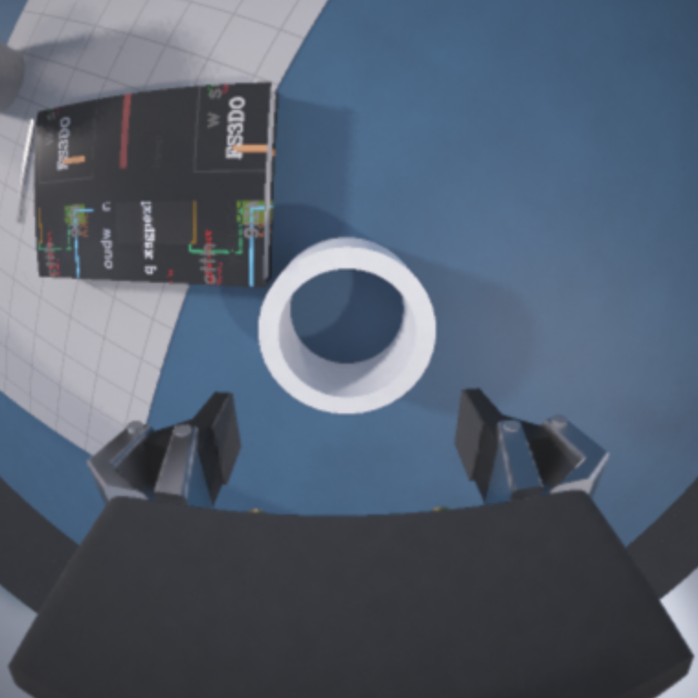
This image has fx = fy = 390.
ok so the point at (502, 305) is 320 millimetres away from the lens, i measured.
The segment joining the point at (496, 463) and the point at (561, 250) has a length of 261 millimetres.
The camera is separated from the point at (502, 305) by 320 millimetres.
